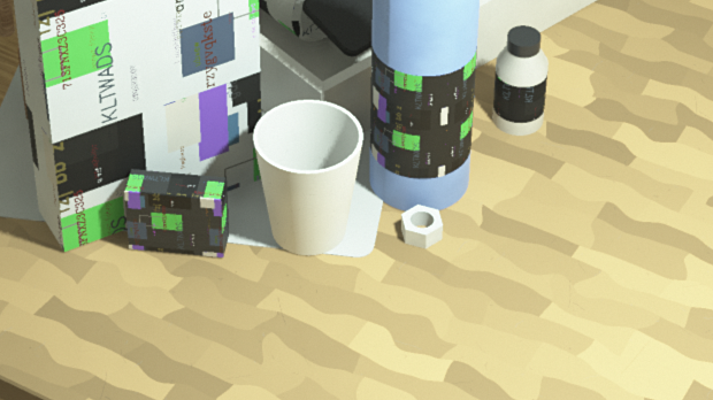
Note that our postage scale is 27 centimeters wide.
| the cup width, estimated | 8 centimeters |
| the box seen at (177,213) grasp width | 9 centimeters |
